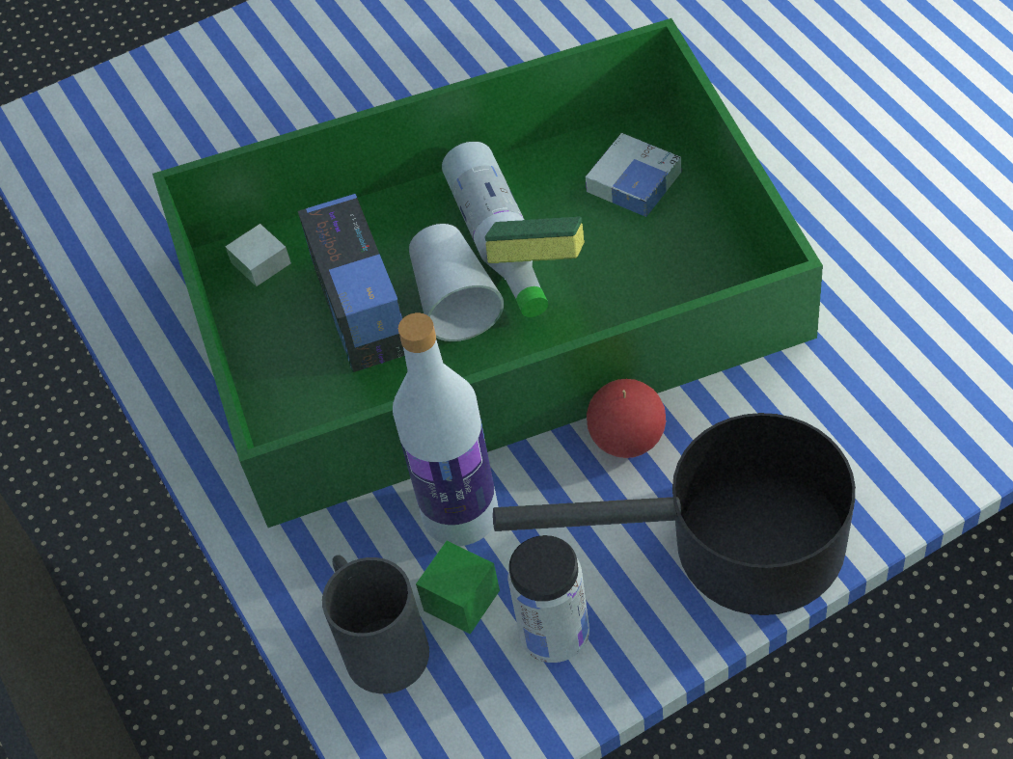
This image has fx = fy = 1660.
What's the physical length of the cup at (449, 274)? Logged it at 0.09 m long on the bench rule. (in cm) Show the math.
Physical size = 9.0 cm, as given
Answer: 9.0 cm
